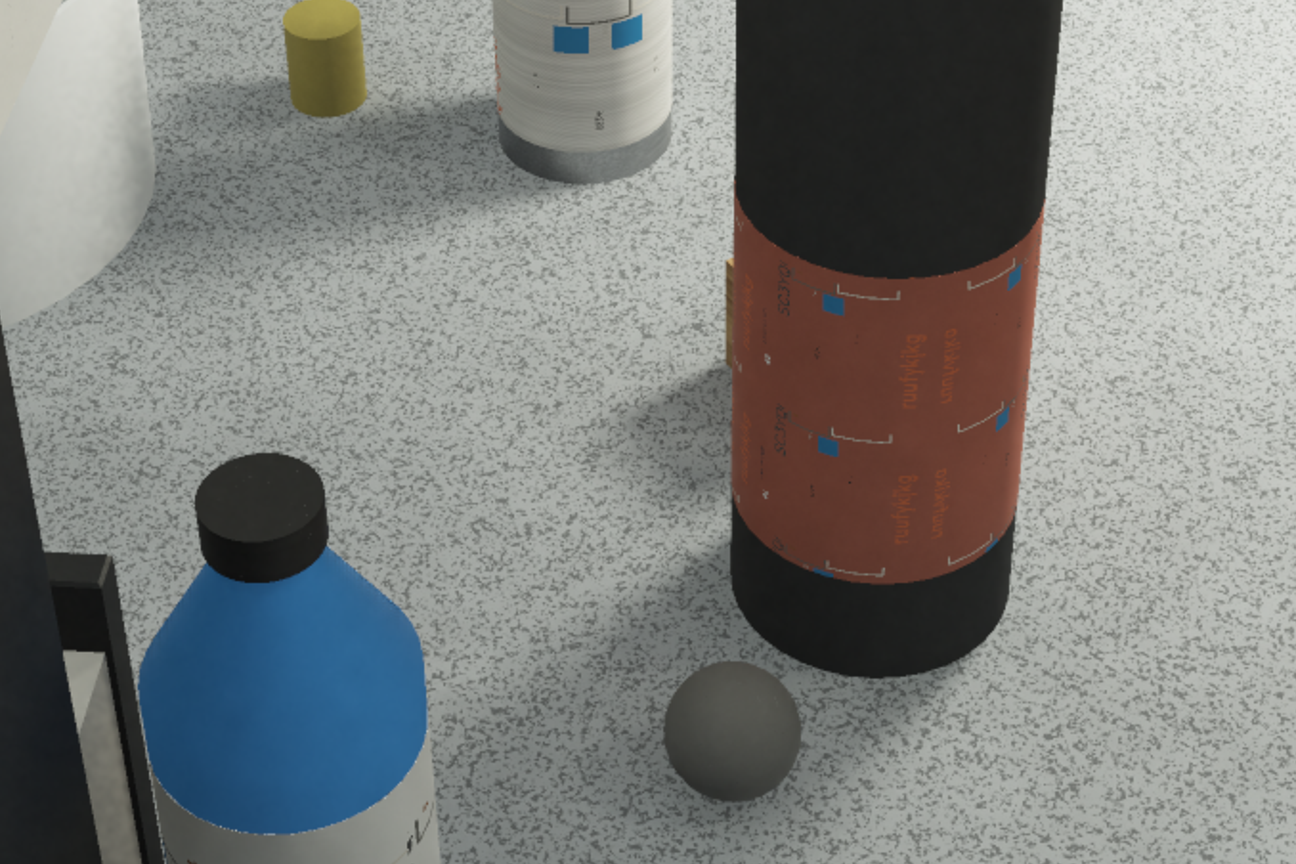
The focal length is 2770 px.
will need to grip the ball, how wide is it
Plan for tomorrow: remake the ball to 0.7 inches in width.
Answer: Approx. 1.5 inches.
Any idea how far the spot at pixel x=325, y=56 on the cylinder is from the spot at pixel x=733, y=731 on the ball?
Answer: Approx. 15.1 inches.
